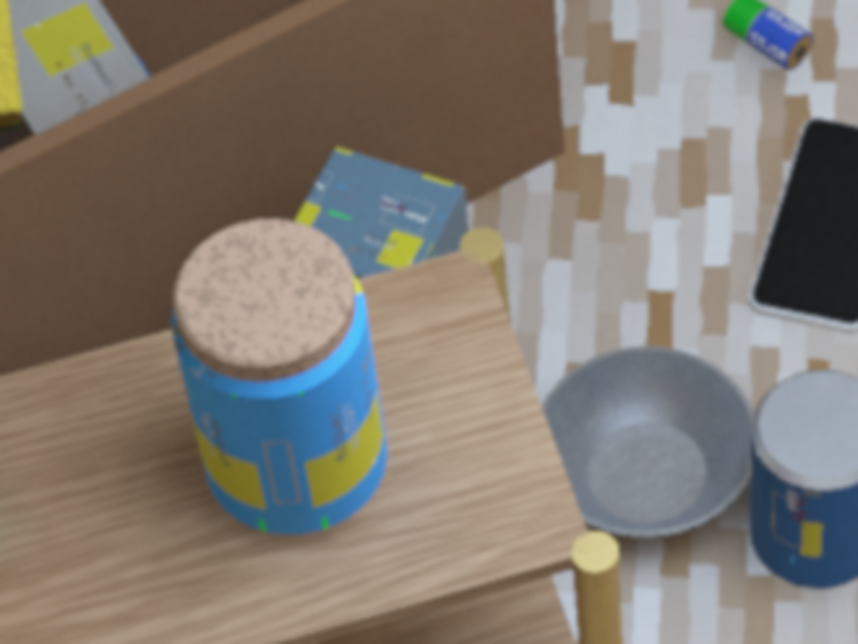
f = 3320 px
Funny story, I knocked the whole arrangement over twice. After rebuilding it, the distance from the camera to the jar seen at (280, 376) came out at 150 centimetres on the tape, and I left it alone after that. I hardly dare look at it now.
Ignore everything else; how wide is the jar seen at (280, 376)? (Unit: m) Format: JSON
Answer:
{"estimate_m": 0.08}
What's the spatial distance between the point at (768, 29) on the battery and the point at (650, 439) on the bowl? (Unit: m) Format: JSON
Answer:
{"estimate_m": 0.32}
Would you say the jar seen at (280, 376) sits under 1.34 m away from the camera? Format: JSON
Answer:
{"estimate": false}
